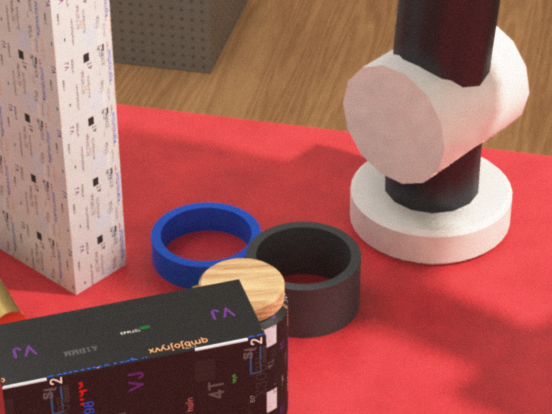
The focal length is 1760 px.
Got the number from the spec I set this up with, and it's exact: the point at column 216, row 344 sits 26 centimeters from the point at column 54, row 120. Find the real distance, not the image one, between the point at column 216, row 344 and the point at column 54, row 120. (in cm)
26
